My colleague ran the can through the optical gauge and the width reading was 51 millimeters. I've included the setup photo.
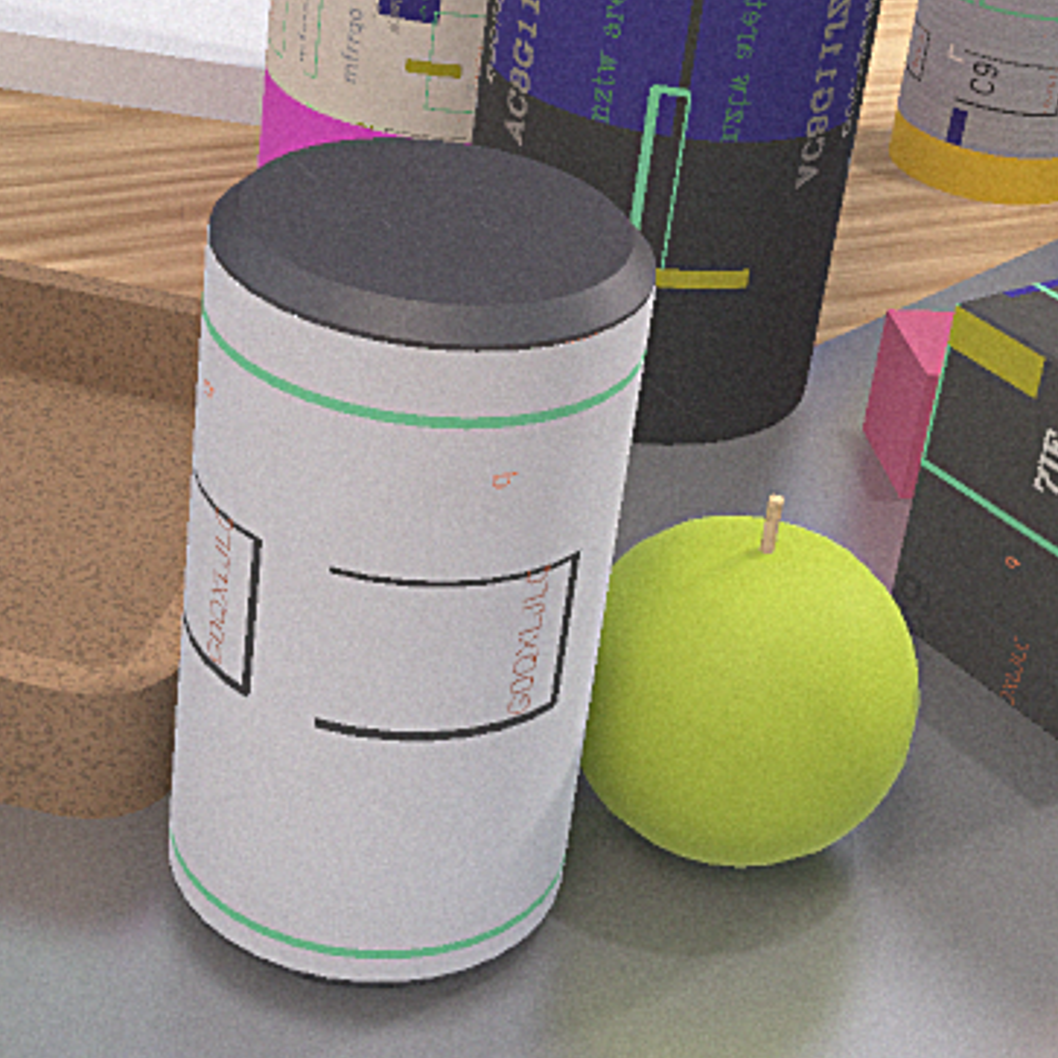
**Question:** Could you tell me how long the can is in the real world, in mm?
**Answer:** 106 millimeters

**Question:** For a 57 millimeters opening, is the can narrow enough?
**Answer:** yes

